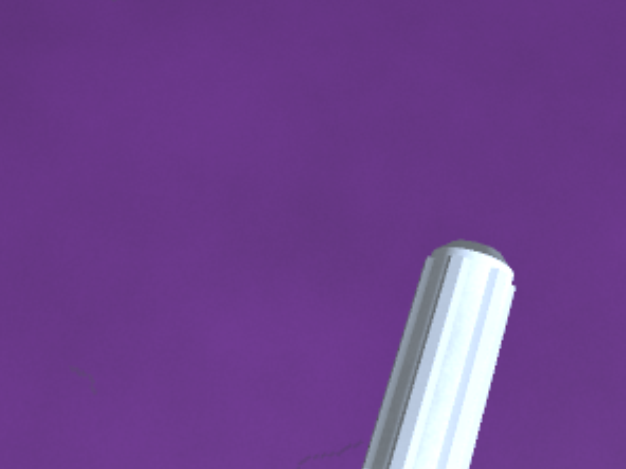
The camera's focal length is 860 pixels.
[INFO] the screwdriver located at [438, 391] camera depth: 16.1 centimeters
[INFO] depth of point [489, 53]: 20.6 centimeters
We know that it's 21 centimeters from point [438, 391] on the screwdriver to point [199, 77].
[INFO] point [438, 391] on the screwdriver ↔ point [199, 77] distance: 21 centimeters
